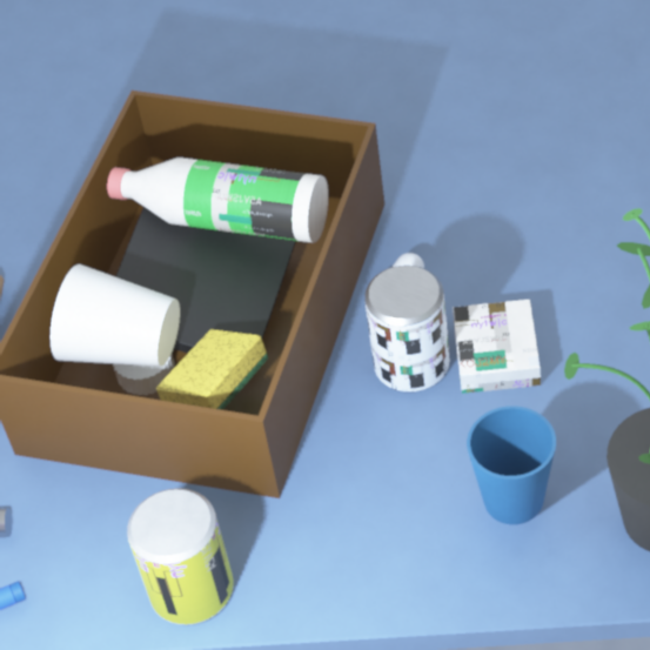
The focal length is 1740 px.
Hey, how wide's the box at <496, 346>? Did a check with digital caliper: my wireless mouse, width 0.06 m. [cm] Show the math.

Distance ~ 169.2 cm
Endpoints: (458, 350), (535, 341)
Apparent size = sqrt((535 - 458)**2 + (350 - 341)**2) = 78 px
True size = distance * apparent size / focal length = 169.2 * 78 / 1740 = 7.6 cm
